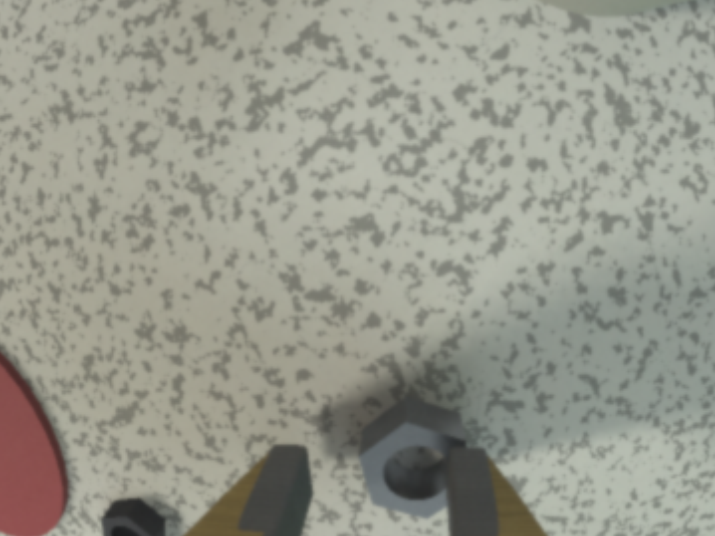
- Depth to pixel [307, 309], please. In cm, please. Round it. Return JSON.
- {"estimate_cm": 12}
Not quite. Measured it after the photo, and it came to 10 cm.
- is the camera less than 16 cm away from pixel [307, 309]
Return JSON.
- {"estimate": true}
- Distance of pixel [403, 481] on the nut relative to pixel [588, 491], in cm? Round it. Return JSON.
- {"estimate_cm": 5}
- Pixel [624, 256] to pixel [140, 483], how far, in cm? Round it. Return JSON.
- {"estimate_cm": 13}
